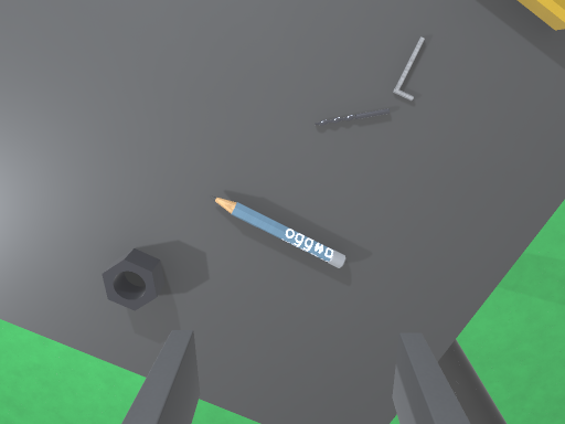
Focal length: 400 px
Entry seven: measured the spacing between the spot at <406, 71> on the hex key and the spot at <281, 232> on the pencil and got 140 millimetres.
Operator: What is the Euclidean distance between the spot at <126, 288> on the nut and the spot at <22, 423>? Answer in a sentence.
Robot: It comes to 1611 millimetres.
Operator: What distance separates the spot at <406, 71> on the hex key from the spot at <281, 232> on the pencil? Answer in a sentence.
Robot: It comes to 140 millimetres.
